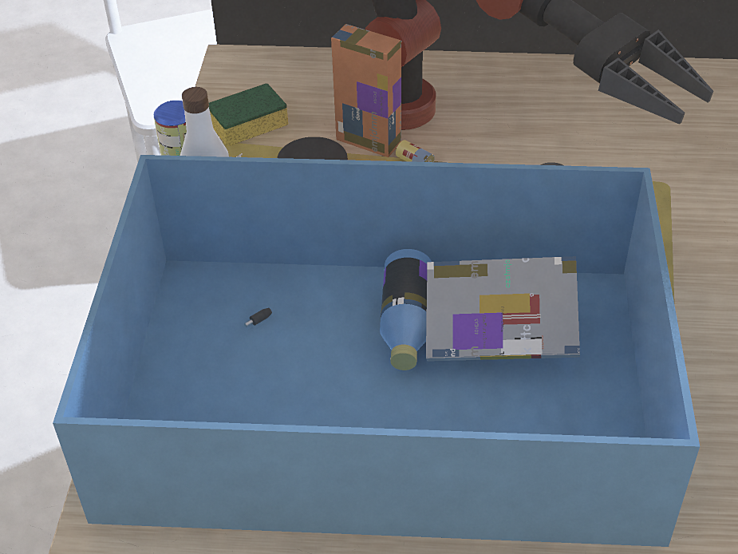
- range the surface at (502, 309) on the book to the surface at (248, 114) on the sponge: 53.5 cm.
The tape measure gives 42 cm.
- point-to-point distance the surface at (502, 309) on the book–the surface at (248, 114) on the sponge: 42 cm.
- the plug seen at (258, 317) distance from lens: 107 cm.
